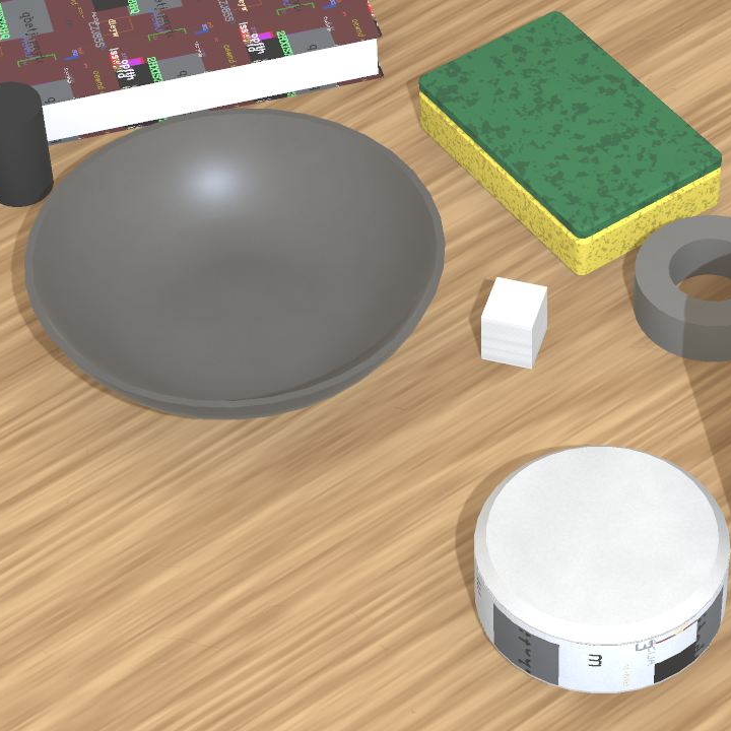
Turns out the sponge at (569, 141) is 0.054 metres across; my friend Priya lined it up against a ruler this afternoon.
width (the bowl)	0.11 metres.
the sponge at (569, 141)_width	0.054 metres.
